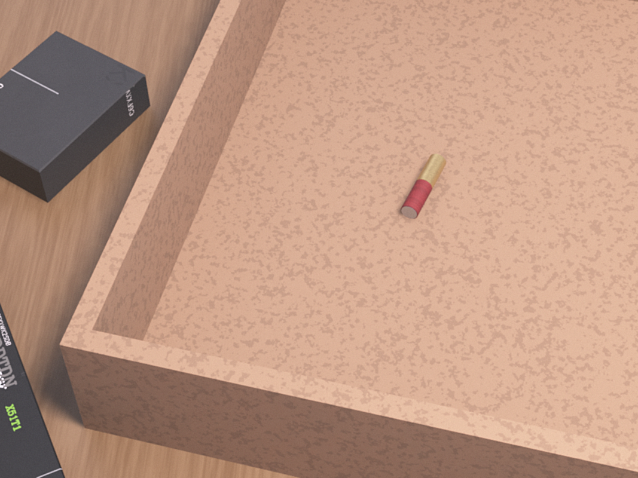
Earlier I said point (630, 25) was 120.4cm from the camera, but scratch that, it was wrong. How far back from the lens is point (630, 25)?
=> approx. 83.2cm
